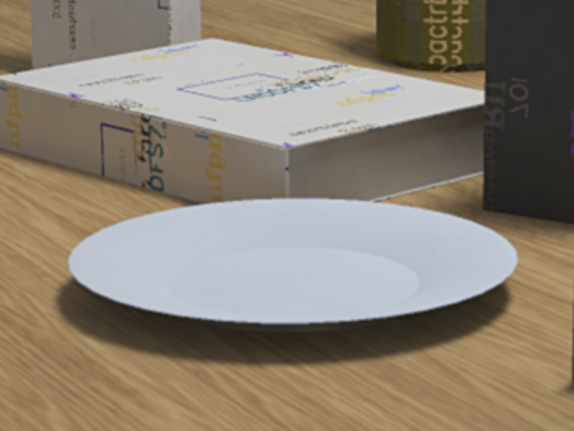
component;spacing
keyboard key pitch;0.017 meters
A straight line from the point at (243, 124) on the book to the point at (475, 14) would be 0.311 meters long.
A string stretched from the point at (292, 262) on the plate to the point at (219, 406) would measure 0.163 meters.
